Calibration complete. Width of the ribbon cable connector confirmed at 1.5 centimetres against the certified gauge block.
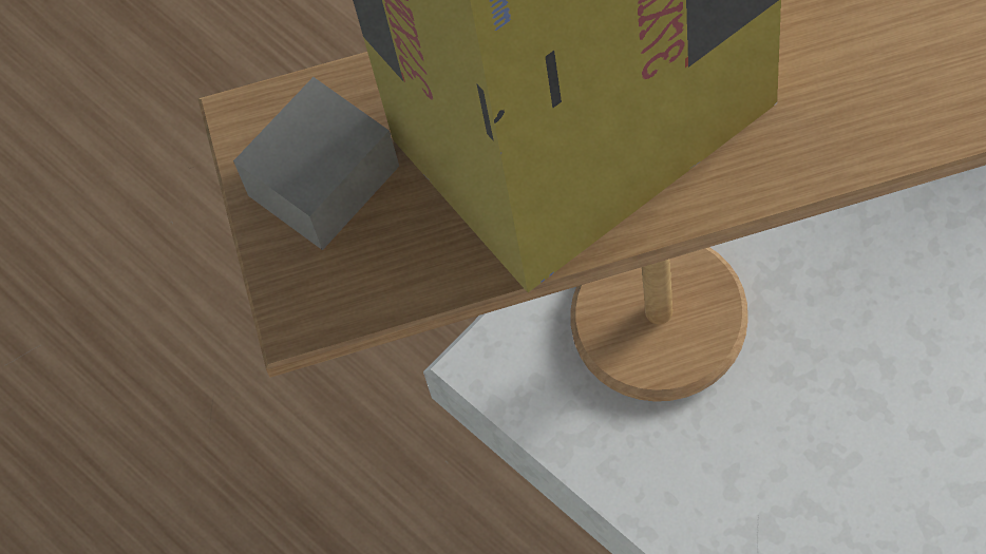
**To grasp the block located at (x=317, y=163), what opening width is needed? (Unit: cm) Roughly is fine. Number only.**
4

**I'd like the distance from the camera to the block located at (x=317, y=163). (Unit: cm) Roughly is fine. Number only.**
65

